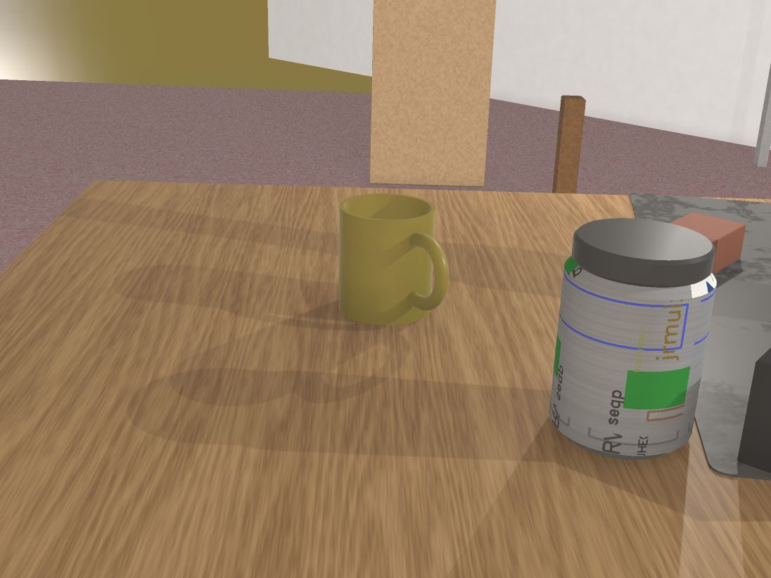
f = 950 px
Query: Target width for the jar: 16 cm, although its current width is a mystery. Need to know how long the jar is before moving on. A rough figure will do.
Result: 13 cm
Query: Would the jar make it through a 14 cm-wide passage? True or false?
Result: true
